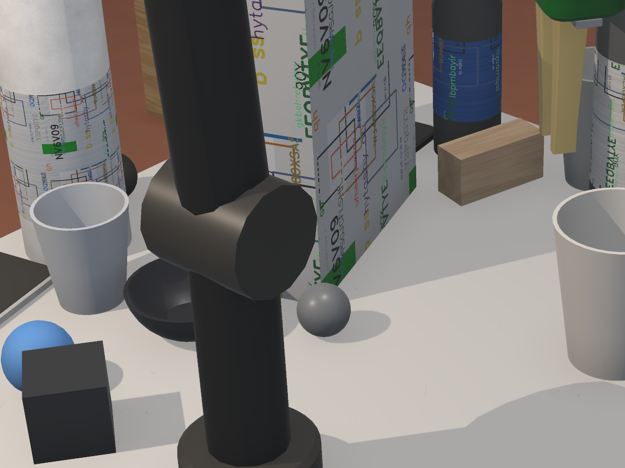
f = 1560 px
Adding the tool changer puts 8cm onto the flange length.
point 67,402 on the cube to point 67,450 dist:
4cm.
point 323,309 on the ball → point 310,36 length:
20cm.
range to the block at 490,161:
131cm.
